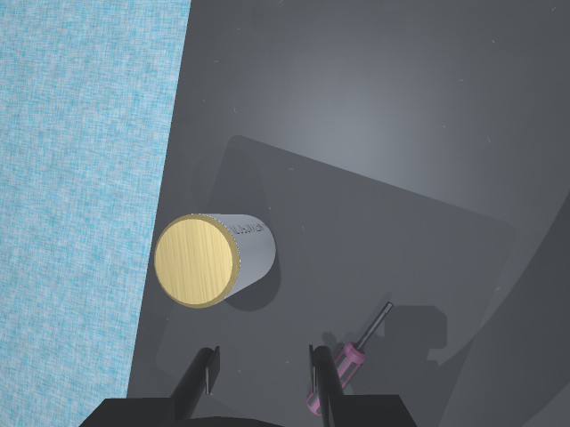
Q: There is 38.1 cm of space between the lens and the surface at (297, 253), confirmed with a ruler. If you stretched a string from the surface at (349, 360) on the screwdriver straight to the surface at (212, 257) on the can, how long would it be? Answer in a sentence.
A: It comes to 18 cm.
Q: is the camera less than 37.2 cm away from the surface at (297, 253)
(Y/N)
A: N
